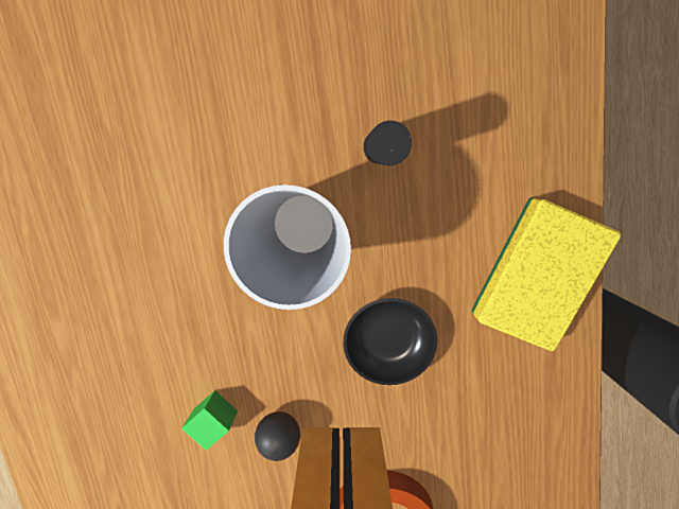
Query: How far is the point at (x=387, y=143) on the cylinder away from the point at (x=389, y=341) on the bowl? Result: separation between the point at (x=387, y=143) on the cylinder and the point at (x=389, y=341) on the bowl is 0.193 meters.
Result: I get 0.193 meters.
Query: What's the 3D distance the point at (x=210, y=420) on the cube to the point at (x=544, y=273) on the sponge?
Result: 0.319 meters
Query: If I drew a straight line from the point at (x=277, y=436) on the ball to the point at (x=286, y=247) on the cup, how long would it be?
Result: I get 0.168 meters.
